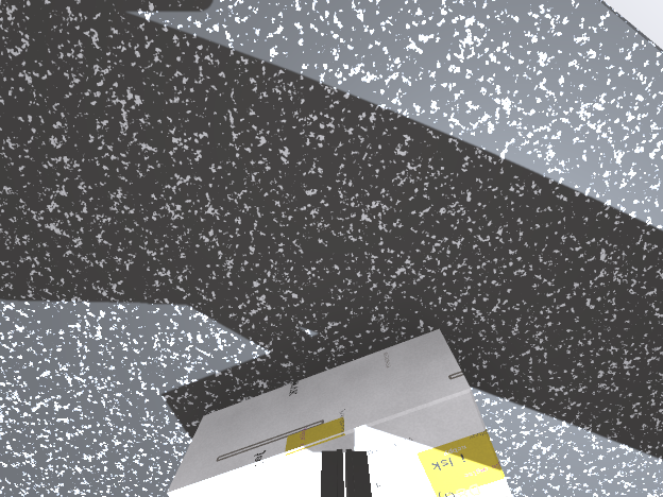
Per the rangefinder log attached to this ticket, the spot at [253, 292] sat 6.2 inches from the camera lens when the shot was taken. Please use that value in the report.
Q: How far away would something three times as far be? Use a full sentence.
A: That comes to 18.6 inches.
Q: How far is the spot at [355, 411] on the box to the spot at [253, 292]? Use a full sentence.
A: Going straight from the spot at [355, 411] on the box to the spot at [253, 292] covers 2.4 inches.
